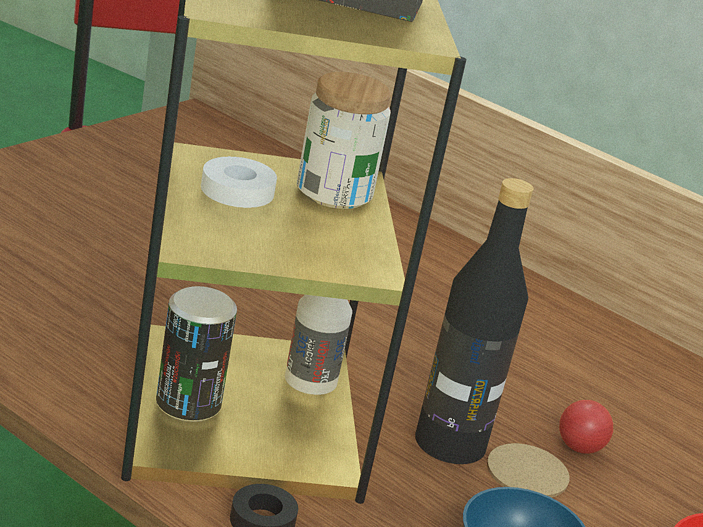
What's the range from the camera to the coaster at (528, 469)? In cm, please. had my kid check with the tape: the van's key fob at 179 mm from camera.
140.5 centimetres or so.
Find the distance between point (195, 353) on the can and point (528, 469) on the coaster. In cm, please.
Roughly 36.7 centimetres.
